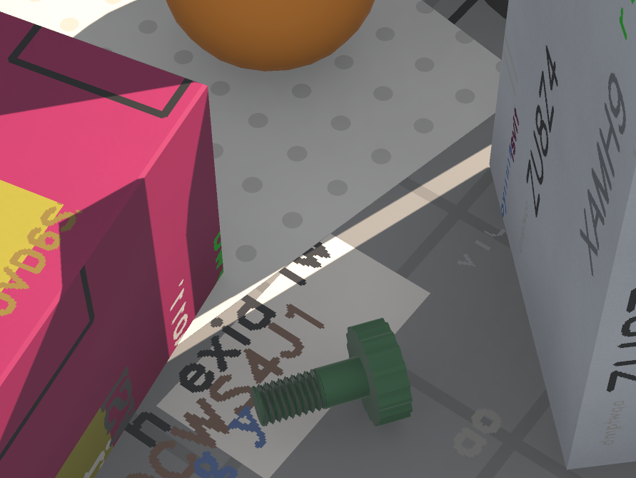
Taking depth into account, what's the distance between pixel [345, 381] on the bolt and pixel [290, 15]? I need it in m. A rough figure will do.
~0.1 m
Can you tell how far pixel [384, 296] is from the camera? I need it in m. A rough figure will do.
~0.42 m
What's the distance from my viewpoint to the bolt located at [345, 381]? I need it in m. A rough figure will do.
~0.39 m
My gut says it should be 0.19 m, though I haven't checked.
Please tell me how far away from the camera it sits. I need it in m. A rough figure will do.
~0.39 m
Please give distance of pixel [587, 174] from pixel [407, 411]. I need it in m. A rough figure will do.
~0.08 m
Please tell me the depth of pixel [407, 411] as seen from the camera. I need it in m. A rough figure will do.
~0.39 m
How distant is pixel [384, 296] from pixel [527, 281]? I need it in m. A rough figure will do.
~0.04 m
